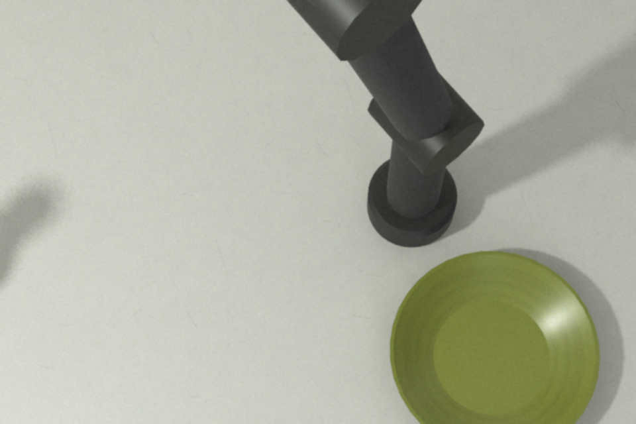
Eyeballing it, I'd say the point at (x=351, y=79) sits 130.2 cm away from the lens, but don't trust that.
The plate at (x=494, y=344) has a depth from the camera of 105.3 cm.
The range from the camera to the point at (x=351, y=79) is 113.3 cm.
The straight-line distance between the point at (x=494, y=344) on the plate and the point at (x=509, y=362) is 1.8 cm.
